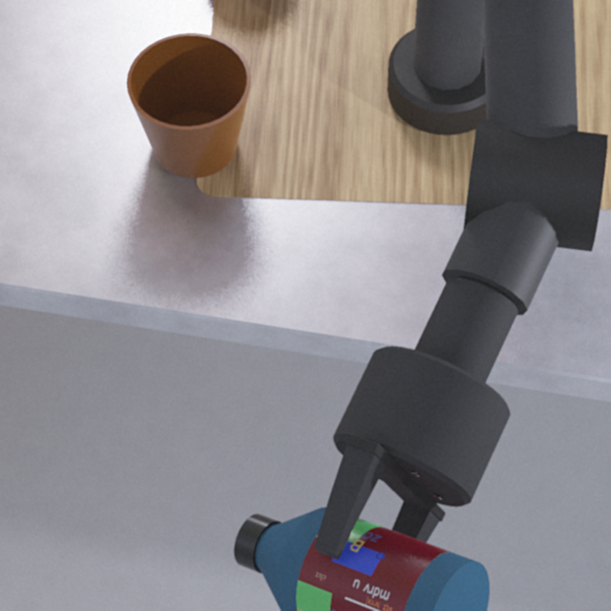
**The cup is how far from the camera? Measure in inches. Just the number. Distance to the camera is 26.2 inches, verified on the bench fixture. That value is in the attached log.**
26.2

